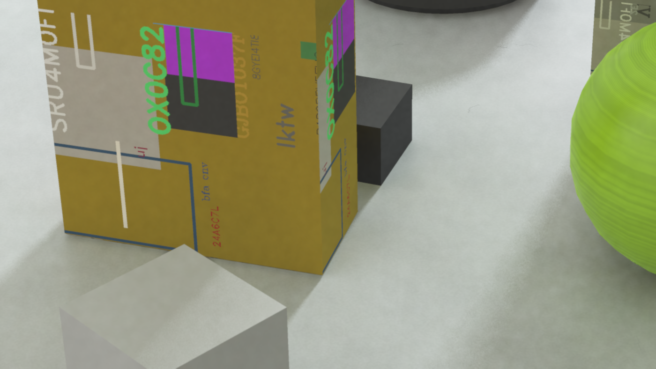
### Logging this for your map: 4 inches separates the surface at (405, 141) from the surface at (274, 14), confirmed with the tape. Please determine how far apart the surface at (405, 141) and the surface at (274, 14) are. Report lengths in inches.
4 inches

